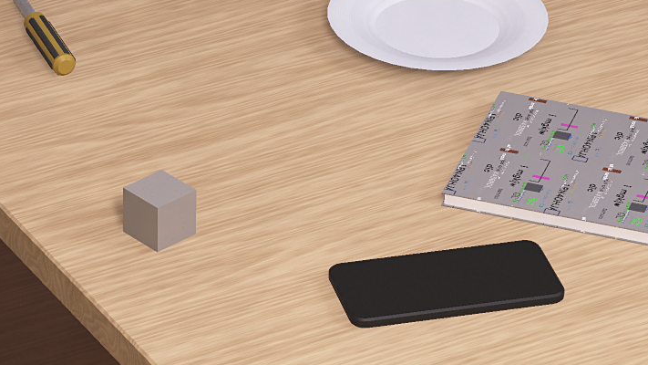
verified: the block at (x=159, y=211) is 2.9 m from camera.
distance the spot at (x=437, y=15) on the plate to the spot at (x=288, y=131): 0.21 m
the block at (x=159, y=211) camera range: 2.9 m
